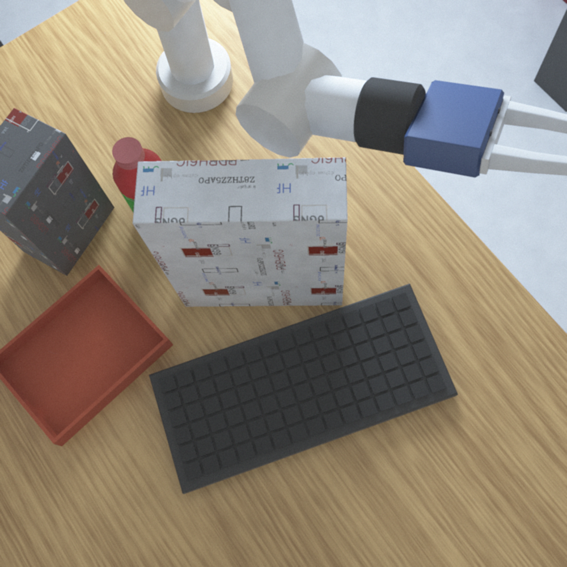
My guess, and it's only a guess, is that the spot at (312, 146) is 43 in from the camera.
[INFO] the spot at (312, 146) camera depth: 33.6 in.
